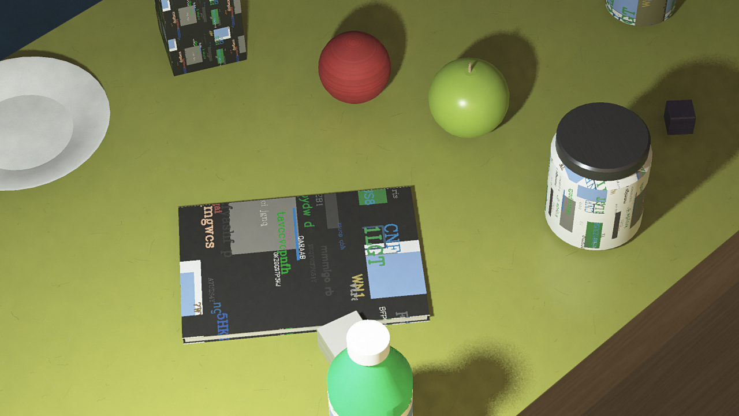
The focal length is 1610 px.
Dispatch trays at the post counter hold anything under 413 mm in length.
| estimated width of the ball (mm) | 65 |
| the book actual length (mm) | 203 |
